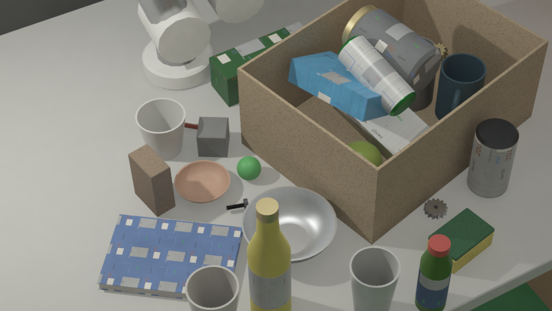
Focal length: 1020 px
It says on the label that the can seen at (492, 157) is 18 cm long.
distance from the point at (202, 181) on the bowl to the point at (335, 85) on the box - 37 cm
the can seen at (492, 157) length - 18 cm
